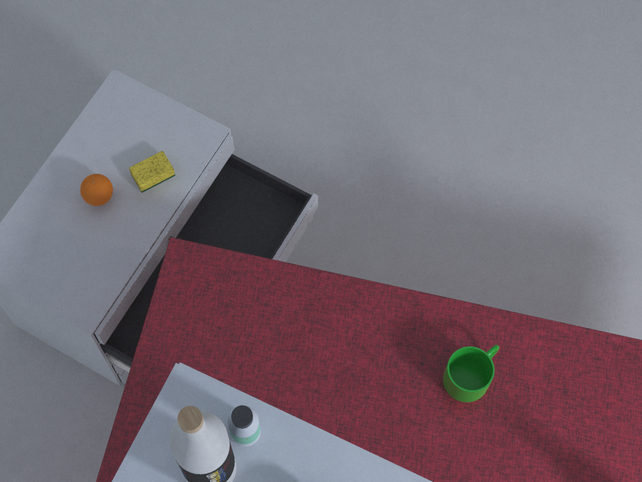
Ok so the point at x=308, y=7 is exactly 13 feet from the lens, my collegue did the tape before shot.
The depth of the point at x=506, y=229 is 12 feet.
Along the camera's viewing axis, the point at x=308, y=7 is 13 feet out.
